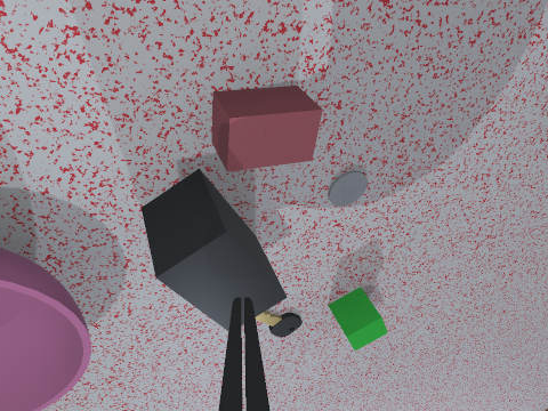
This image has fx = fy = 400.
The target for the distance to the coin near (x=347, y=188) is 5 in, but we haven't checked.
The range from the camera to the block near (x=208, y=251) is 6 in.
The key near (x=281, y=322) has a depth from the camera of 10 in.
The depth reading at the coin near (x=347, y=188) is 8 in.
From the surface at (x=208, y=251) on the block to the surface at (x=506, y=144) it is 7 in.
